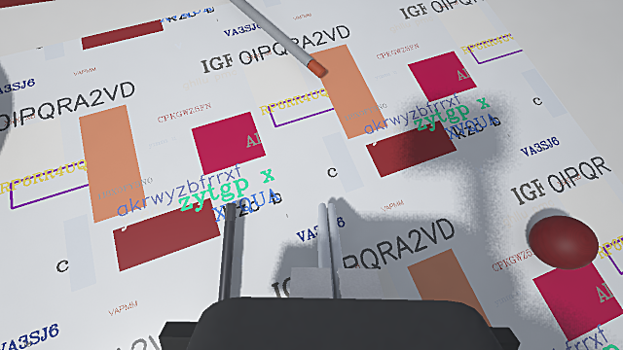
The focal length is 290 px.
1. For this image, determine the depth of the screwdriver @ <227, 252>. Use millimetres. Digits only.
148
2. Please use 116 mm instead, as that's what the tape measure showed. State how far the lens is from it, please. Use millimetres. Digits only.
116
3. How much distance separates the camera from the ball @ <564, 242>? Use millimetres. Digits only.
112
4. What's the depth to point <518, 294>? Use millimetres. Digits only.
124
